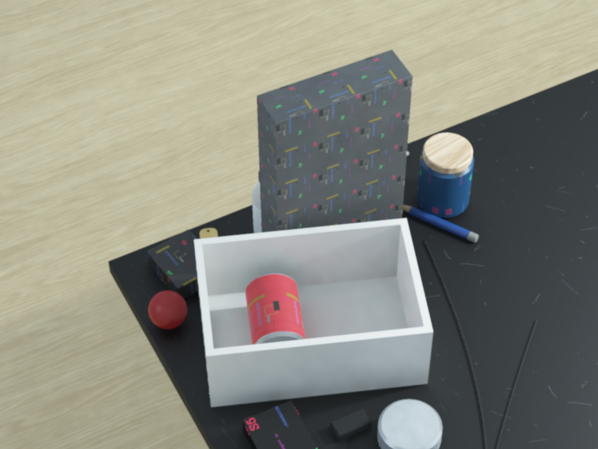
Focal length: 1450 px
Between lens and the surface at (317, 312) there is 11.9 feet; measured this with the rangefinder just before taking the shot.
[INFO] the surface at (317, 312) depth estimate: 11.9 feet
